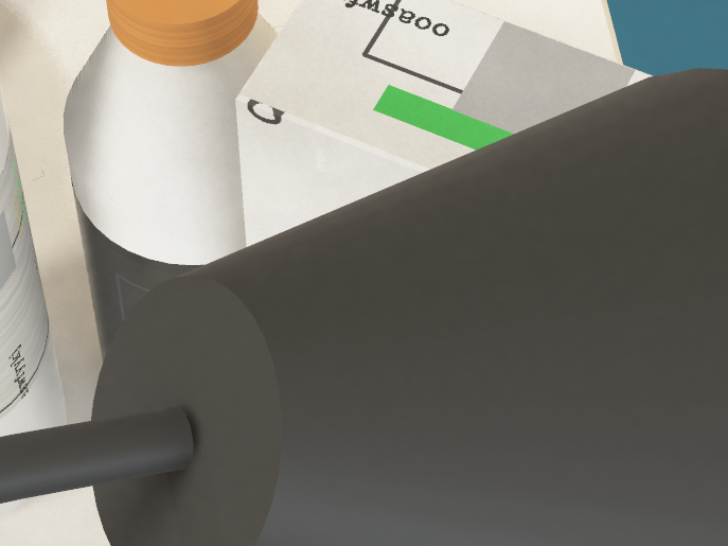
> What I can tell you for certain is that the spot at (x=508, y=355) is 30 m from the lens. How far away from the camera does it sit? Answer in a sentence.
30 m can't be right. It looks like about 30cm.
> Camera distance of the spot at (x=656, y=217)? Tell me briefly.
Somewhere near 31cm.
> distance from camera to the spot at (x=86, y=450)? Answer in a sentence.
I'd say 29cm.
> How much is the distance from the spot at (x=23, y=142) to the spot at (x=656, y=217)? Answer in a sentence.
That's roughly 36cm.
